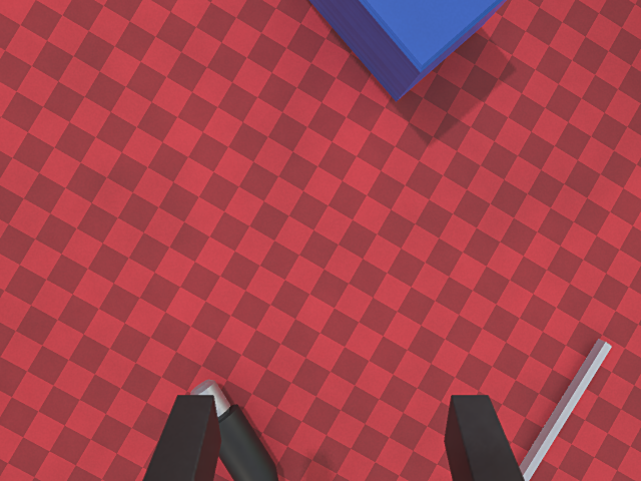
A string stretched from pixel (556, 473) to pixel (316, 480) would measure 9.7 cm.
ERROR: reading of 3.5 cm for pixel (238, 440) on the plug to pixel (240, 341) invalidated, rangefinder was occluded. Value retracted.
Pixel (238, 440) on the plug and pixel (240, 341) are 3.6 cm apart.
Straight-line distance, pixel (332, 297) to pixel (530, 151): 9.8 cm.
